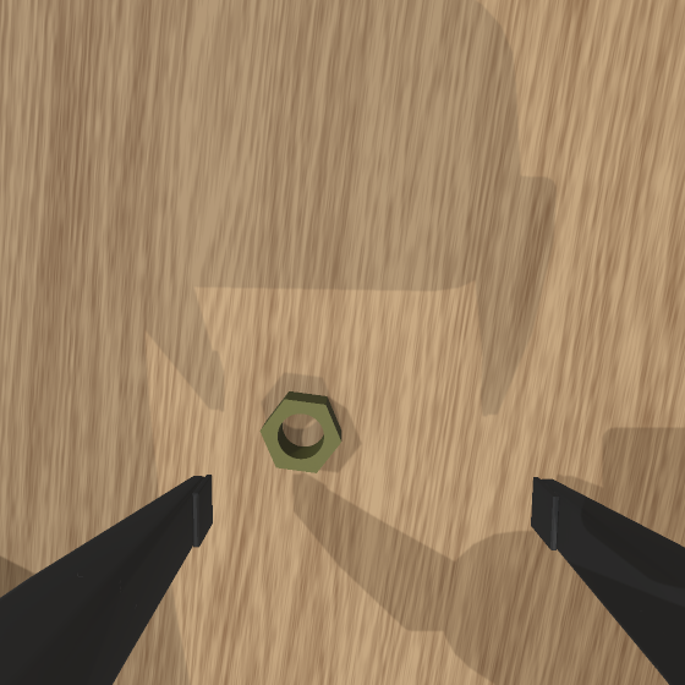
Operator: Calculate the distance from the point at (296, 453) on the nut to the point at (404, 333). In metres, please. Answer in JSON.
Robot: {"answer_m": 0.06}
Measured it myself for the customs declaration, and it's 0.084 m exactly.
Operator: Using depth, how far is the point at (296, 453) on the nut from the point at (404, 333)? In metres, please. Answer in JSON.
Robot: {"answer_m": 0.084}
